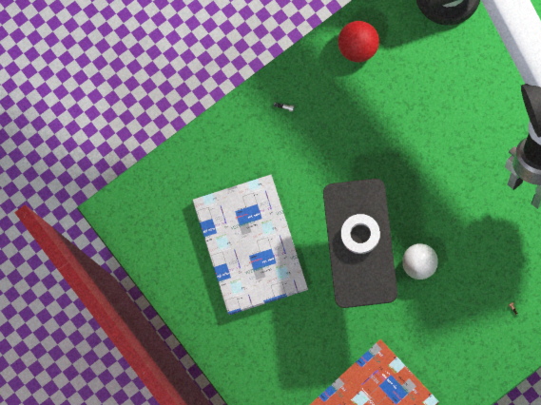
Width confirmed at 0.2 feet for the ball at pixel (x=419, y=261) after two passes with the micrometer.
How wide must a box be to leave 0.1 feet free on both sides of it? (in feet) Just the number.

0.4

